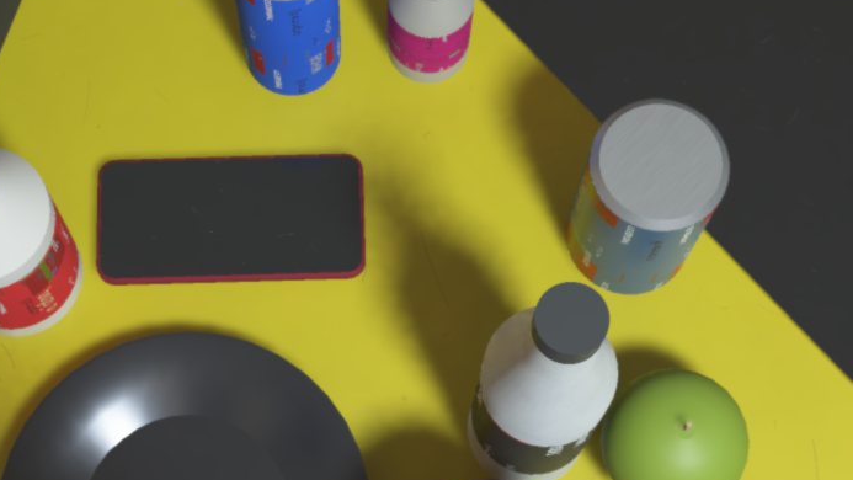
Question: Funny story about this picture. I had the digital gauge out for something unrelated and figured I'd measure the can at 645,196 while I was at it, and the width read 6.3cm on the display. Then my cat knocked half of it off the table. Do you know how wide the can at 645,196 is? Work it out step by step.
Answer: Actual size = 6.3 cm (from the question)
Answer: 6.3 cm
